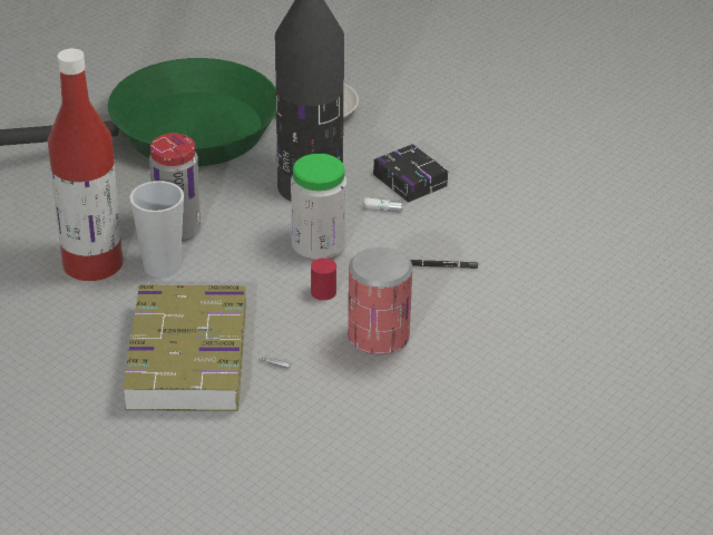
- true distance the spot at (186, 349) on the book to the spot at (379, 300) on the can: 0.8 ft
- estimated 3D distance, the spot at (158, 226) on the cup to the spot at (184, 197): 0.3 ft
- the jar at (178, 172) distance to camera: 6.6 ft
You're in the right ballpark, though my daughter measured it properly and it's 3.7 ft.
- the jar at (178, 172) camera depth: 3.7 ft
